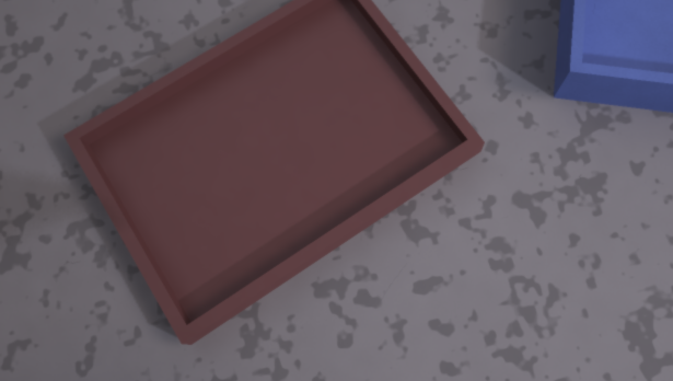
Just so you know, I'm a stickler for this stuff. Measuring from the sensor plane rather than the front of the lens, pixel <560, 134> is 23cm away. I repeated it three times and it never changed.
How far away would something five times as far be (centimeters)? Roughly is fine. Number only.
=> 115
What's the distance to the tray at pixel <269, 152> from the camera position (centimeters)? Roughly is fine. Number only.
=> 24
